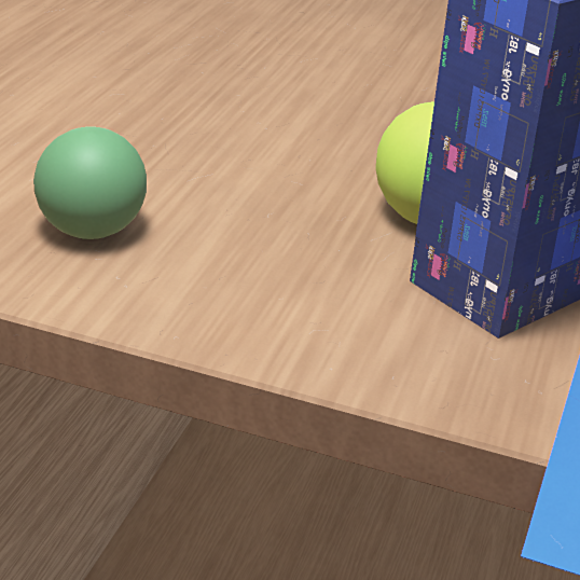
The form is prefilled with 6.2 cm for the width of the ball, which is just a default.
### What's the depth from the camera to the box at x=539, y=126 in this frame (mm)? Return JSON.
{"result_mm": 534}

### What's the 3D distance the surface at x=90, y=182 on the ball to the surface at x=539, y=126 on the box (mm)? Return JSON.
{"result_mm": 219}

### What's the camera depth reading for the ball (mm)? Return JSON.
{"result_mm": 605}

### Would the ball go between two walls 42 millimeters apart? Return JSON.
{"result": false}

